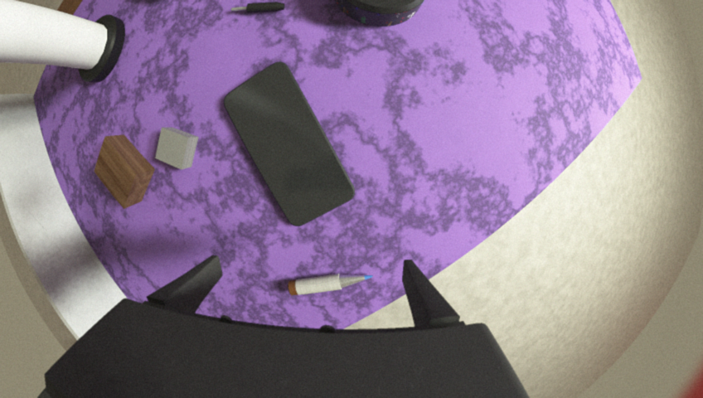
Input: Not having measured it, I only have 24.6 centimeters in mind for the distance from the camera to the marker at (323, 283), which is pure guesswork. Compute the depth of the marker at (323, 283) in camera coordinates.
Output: 23.7 centimeters.
